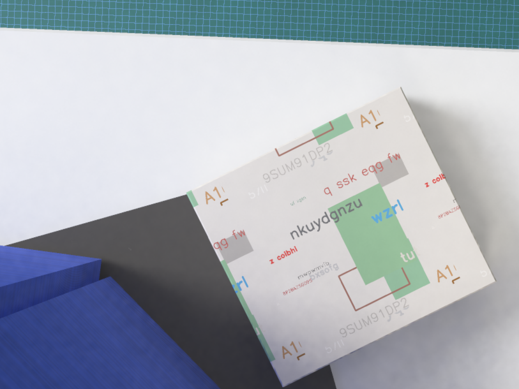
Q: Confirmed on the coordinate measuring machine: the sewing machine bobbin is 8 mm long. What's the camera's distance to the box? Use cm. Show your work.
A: Actual size ~ 12.4 cm
Edge pixels: (234, 289), (448, 184)
Apparent size = sqrt((448 - 234)**2 + (289 - 184)**2) = 238 px
Focal length ~ 840 px
Distance from the camera = focal length * actual size / apparent size = 840 * 12.4 / 238 = 43.8 cm
